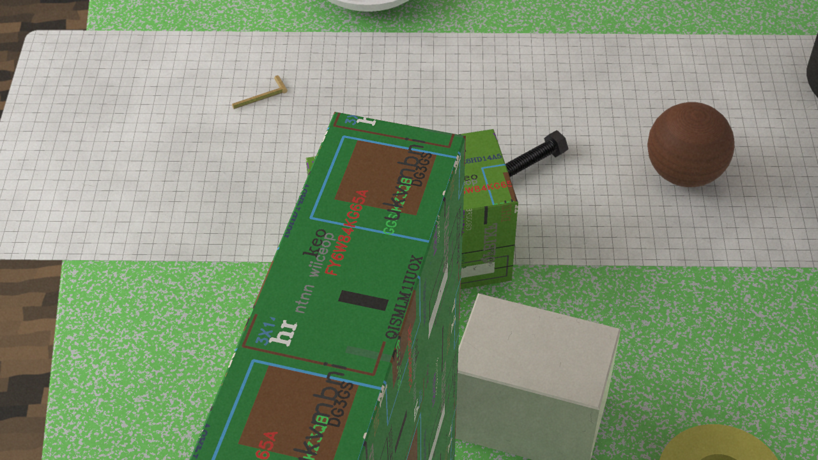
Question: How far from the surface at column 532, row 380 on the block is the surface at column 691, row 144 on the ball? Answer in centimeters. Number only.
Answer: 22.6

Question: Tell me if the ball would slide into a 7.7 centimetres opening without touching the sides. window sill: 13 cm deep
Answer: yep

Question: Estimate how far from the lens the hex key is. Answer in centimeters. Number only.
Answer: 93.7

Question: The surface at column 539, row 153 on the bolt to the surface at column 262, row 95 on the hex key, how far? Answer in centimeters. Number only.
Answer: 20.4

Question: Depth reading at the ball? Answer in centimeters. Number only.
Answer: 84.2

